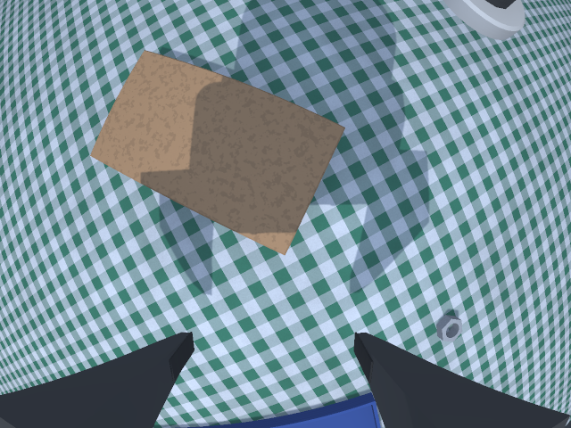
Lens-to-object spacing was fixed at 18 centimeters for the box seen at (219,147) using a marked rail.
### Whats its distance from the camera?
18 centimeters

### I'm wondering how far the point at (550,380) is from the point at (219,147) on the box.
50.5 centimeters

